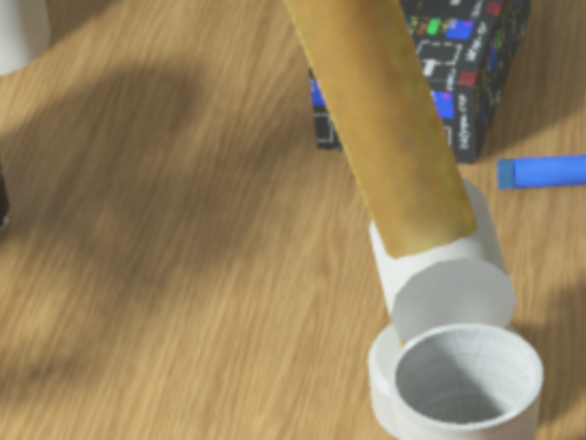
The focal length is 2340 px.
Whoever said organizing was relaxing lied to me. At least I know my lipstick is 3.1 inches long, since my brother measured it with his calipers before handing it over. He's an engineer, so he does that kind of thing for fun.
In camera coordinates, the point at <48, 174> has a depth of 56.2 inches.
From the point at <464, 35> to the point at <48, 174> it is 10.4 inches.
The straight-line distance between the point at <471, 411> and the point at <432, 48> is 12 inches.
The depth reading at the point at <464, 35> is 55 inches.
